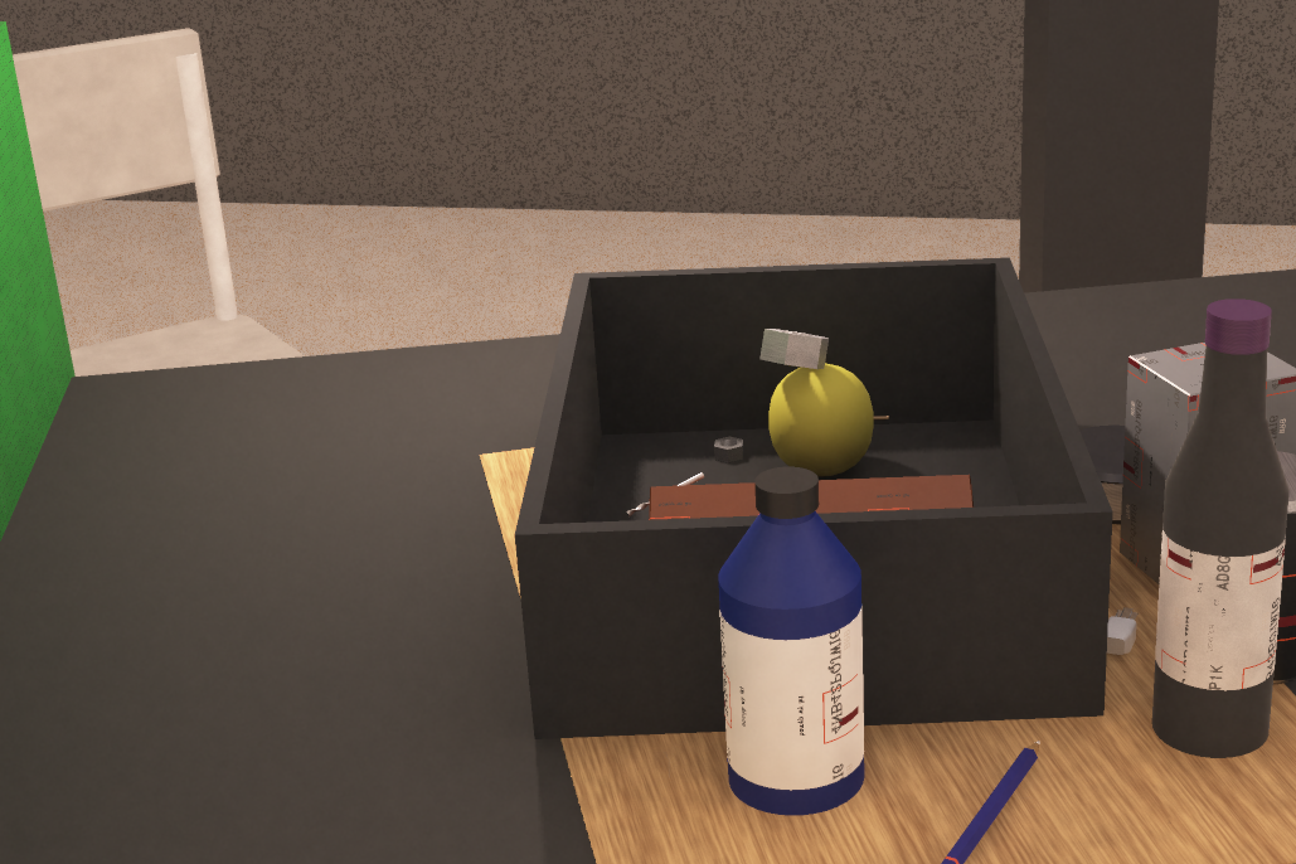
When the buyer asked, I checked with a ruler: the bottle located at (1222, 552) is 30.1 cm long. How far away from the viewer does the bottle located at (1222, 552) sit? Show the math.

Physical size = 30.1 cm (from the question)
Endpoints: (1206, 756), (1242, 300)
Size in pixels = sqrt((1242 - 1206)**2 + (756 - 300)**2) = 457 px
Focal length ~ 1940 px
Distance = focal length * physical size / size in pixels = 1940 * 30.1 / 457 = 127.8 cm
